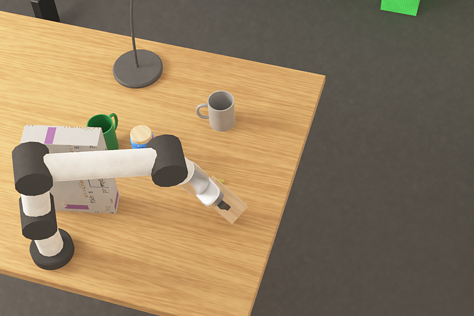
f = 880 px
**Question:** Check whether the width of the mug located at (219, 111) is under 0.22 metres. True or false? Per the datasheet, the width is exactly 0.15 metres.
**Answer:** true

